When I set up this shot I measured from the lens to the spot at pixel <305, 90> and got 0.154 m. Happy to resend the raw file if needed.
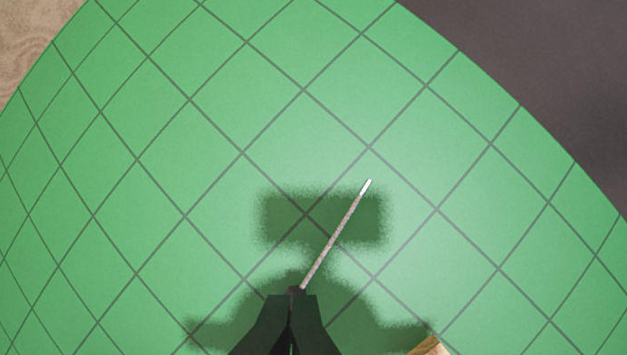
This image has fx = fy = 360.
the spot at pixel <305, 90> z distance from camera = 0.154 m
